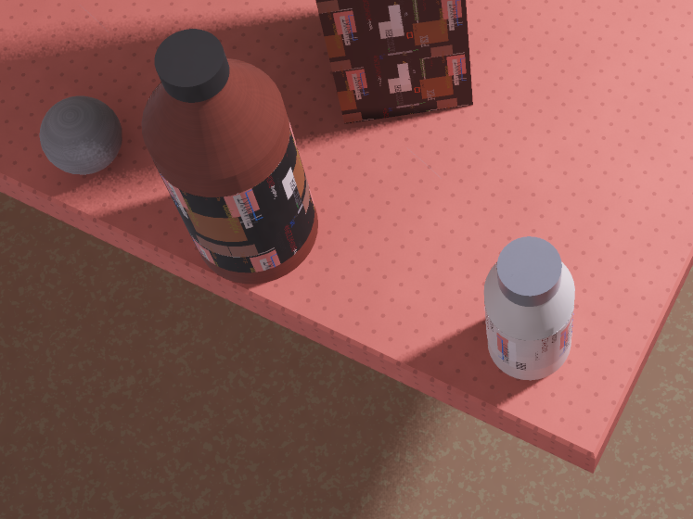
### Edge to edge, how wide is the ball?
around 0.042 metres

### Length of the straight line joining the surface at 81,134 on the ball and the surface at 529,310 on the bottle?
around 0.266 metres

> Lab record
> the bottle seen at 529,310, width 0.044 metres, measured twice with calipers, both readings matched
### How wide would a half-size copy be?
0.022 metres

